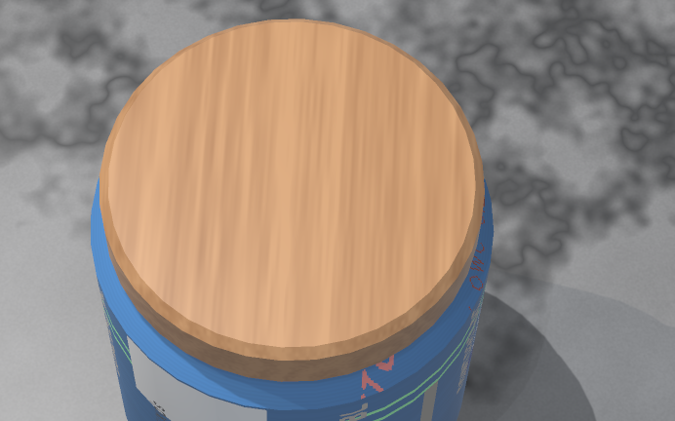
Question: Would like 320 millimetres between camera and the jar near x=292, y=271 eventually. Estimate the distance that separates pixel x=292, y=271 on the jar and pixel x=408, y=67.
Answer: 53 millimetres

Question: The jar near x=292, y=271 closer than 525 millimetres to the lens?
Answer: yes

